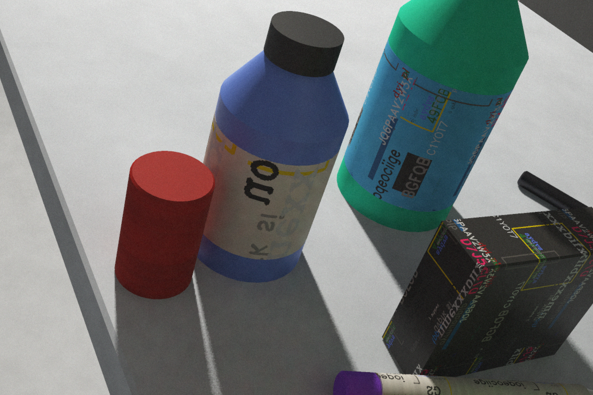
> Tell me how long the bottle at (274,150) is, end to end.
Somewhere around 0.122 metres.
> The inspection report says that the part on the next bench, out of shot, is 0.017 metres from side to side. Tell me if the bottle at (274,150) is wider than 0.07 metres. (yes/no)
no
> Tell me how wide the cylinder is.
Probably around 0.033 metres.
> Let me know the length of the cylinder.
0.063 metres, roughly.
